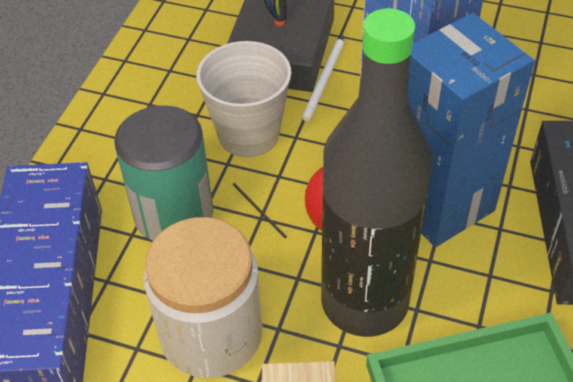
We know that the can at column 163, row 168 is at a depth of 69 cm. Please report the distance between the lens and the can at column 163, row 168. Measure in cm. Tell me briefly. Using the given value, 69 centimeters.
